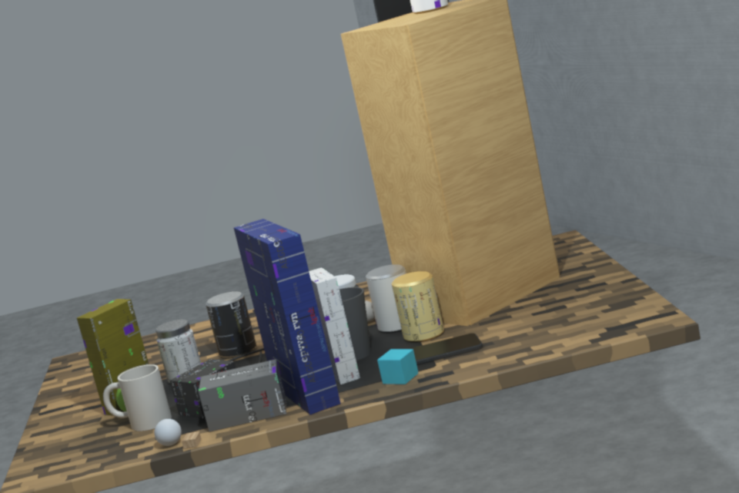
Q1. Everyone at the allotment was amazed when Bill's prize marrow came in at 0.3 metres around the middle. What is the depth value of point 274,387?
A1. 2.09 metres

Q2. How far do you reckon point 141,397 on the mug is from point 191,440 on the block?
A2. 0.16 metres

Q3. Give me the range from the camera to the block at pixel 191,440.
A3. 2.05 metres

